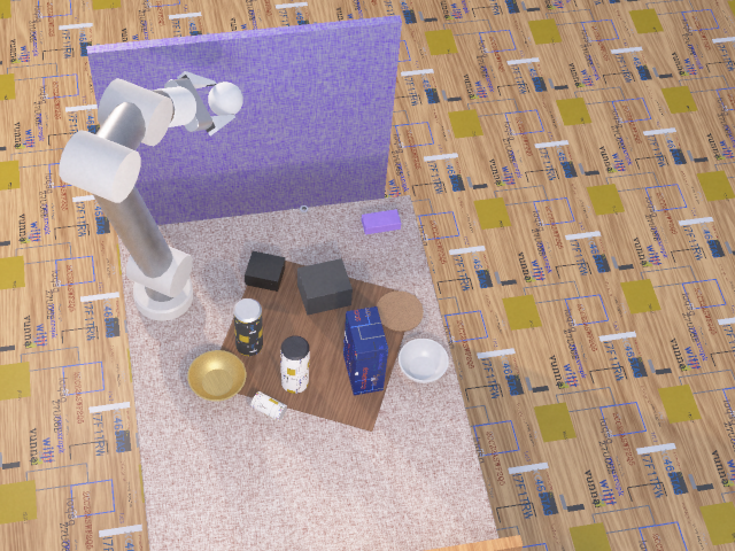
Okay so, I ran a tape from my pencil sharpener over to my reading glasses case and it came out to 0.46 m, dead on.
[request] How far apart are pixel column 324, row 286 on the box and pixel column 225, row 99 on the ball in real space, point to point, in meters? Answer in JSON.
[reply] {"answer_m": 0.41}
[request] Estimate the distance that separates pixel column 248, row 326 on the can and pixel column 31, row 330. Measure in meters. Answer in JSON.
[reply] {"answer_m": 1.32}
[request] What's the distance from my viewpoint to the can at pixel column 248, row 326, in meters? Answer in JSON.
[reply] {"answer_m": 2.43}
